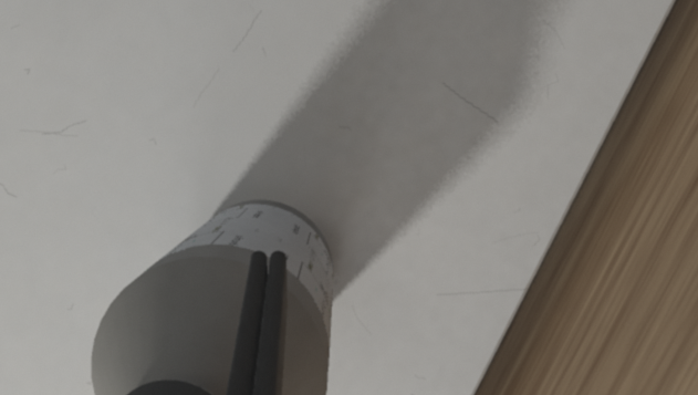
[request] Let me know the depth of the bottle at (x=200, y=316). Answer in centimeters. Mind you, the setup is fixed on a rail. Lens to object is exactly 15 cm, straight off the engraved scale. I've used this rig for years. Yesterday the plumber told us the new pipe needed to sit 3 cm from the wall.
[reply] 15
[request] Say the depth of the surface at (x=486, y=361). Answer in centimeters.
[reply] 28.9
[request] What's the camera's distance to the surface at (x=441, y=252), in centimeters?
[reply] 28.2
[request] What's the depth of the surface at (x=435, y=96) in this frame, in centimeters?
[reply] 27.3
